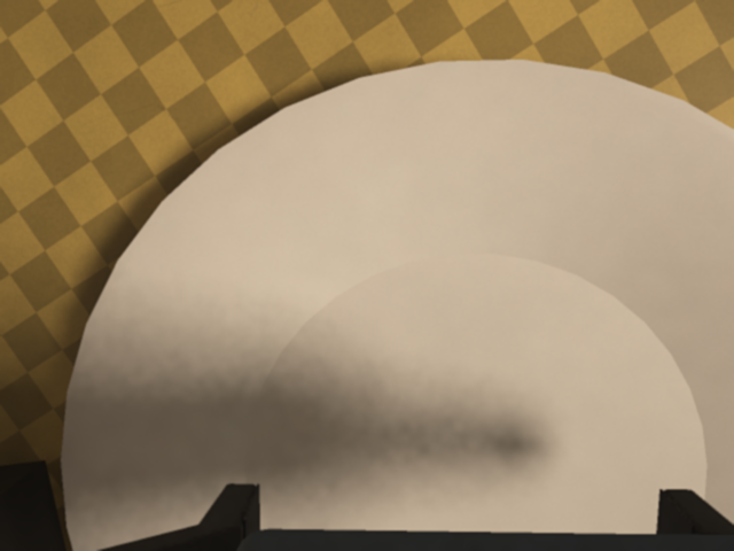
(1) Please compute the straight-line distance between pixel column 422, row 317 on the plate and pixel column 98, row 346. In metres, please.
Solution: 0.088m
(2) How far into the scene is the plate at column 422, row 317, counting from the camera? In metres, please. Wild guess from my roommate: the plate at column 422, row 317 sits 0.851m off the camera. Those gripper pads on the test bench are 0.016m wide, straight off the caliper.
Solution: 0.18m
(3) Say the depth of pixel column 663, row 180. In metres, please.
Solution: 0.162m
